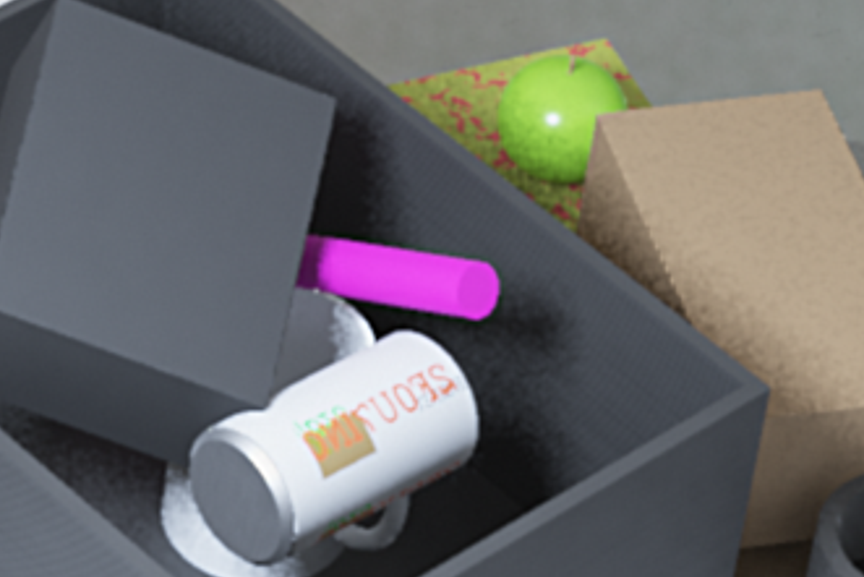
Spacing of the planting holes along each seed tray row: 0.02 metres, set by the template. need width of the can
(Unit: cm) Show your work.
Distance from the camera ≈ 292.1 cm
Edge pixels: (301, 384), (367, 512)
Size in the image = √((367 - 301)² + (512 - 384)²) = 144 px
Focal length ≈ 6650 px
Physical size = distance from the camera · size in the image / focal length = 292.1 · 144 / 6650 = 6.3 cm
